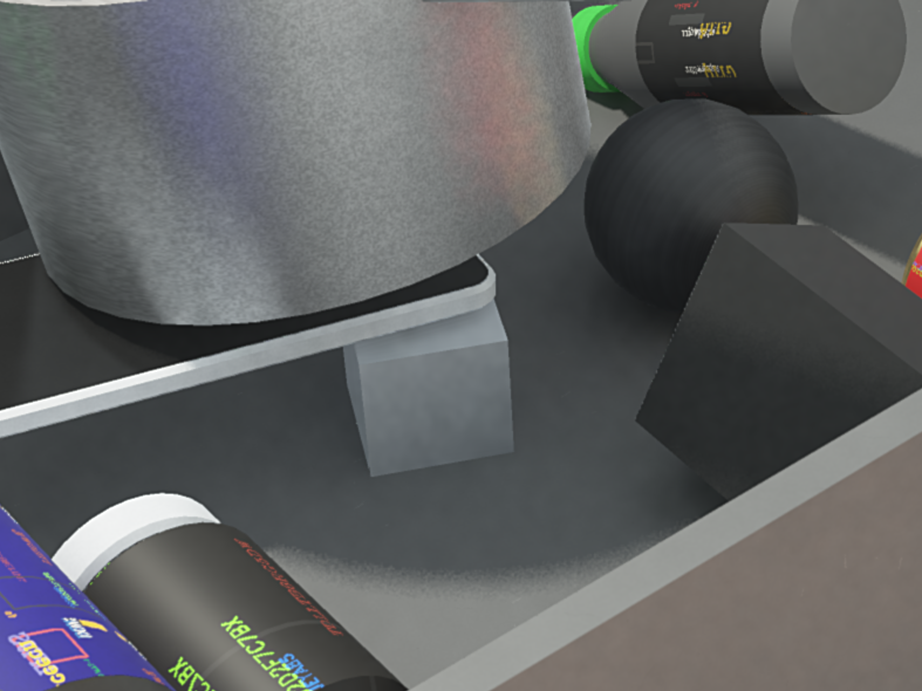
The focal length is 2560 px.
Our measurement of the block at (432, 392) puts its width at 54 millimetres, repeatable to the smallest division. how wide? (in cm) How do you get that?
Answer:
True size ≈ 5.4 cm, as given
There's nothing to calculate: the width is 5.4 cm.
